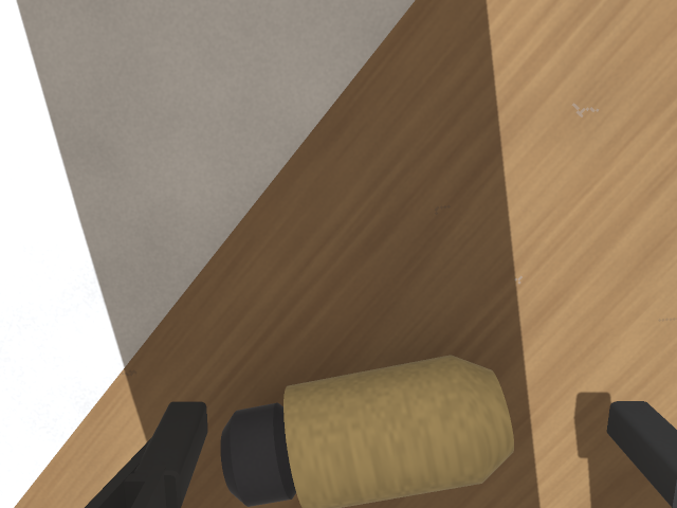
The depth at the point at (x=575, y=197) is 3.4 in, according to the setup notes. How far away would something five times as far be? 17 in
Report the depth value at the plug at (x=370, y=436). Around 3 in
